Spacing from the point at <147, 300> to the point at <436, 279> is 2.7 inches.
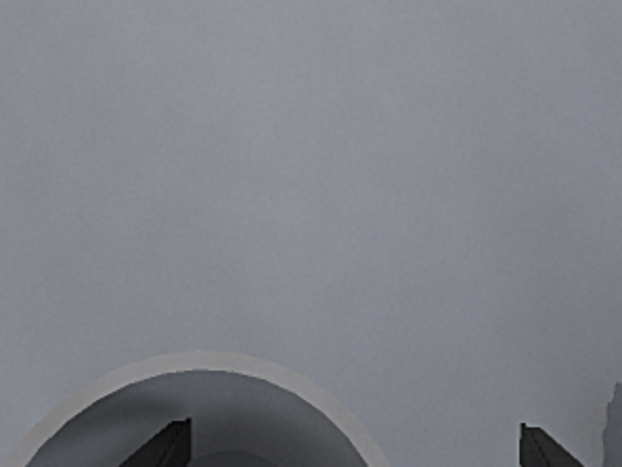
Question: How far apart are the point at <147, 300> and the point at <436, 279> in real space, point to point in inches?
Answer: It comes to 2.7 inches.

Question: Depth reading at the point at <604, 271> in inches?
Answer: 7.4 inches from the camera.

